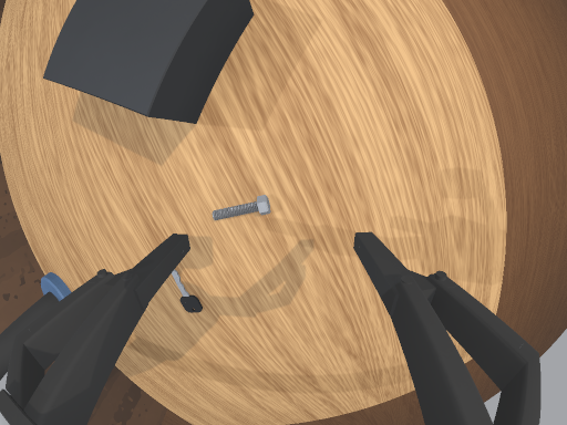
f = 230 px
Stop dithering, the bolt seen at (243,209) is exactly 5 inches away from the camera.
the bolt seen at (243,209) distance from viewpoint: 5 inches
